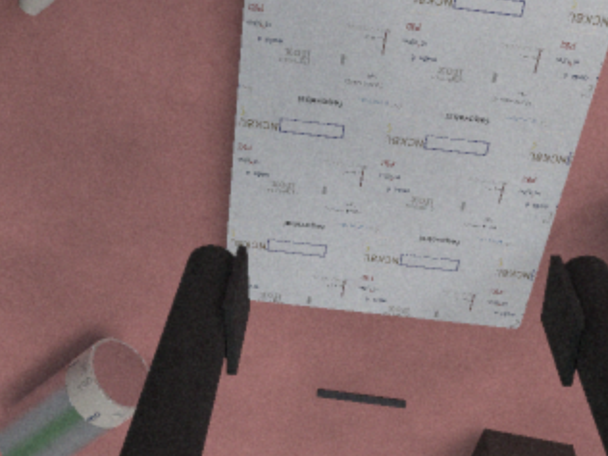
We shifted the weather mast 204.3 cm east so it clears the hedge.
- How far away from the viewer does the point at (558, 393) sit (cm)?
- about 35.3 cm
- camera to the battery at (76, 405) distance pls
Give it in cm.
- about 32.4 cm
